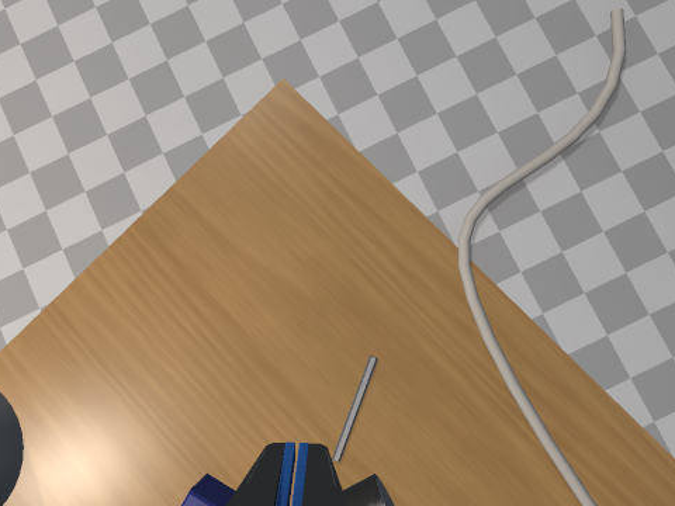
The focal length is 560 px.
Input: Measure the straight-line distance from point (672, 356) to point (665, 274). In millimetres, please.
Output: 37
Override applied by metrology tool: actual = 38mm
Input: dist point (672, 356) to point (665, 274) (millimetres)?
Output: 38
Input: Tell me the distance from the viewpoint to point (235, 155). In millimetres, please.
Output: 282
